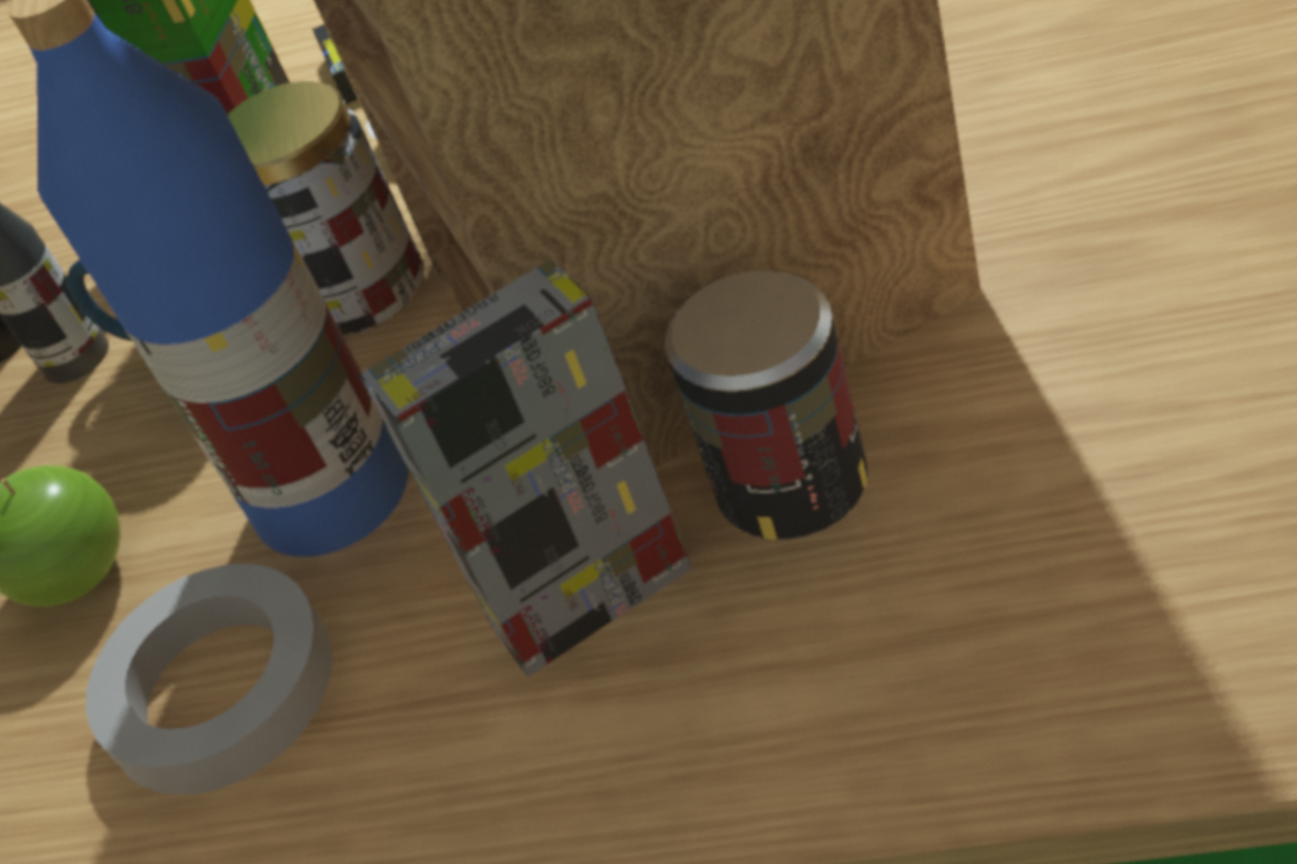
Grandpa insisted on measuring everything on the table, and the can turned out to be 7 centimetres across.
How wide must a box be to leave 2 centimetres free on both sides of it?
11 centimetres

